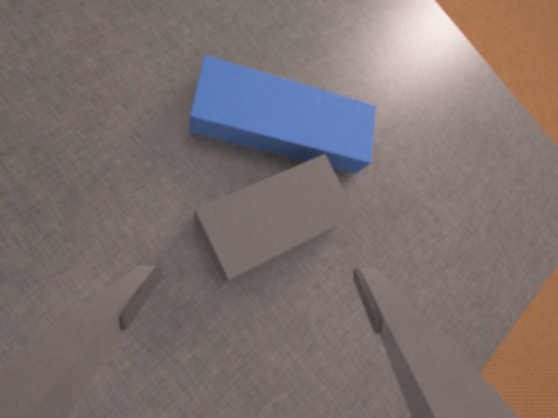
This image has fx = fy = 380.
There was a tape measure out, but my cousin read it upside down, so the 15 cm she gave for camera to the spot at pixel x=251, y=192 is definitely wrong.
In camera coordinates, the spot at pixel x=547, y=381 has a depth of 145 cm.
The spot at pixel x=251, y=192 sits 28 cm from the camera.
